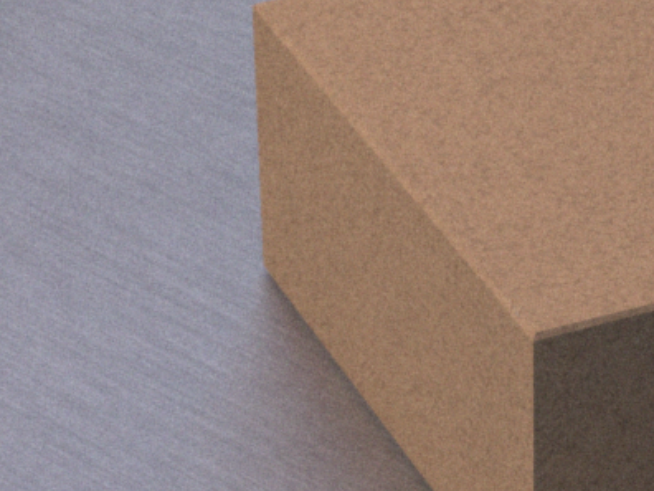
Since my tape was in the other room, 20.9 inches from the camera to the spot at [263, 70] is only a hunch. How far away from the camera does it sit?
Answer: 26.3 inches
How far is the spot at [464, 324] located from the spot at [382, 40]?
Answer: 2.7 inches
